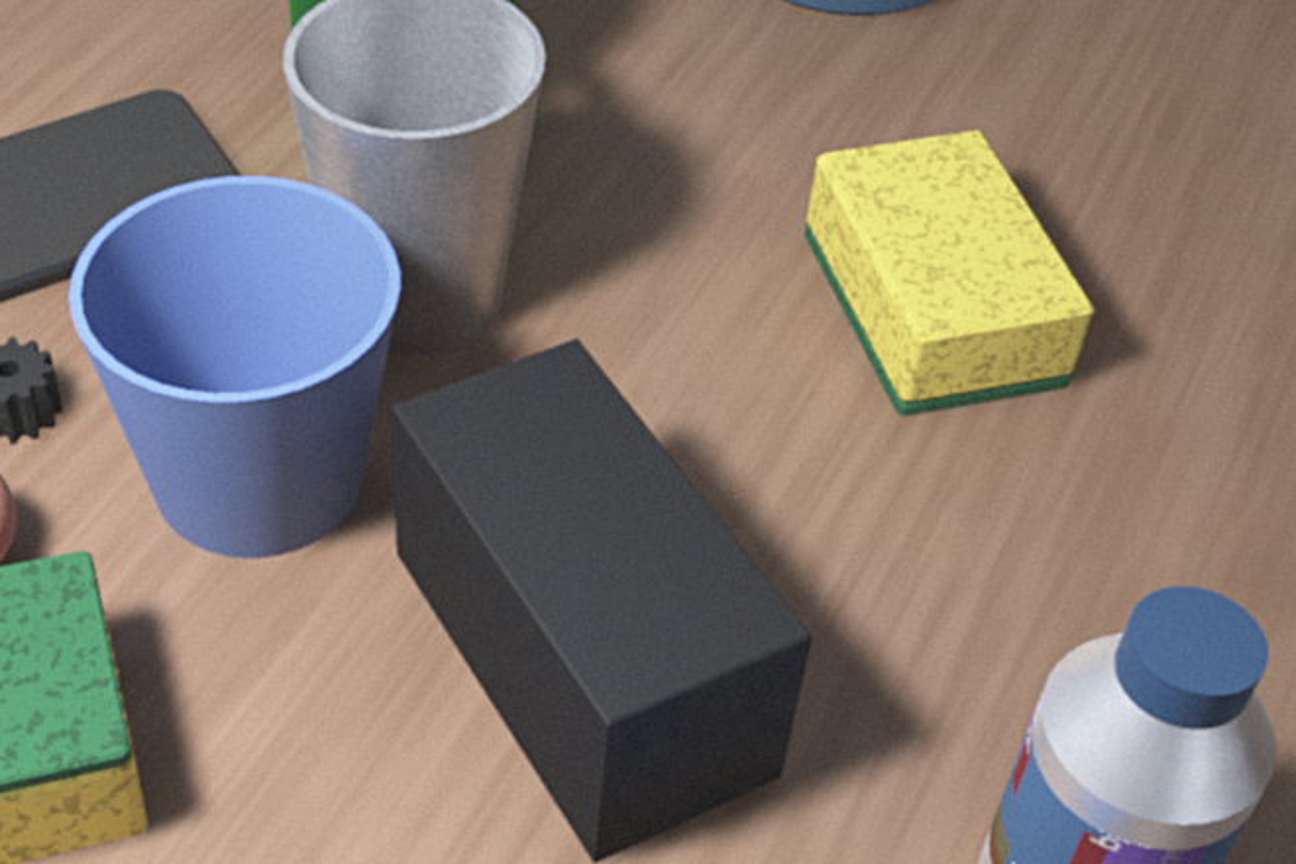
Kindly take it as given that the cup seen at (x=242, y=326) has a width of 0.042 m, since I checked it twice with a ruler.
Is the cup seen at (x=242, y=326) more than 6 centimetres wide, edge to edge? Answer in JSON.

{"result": false}

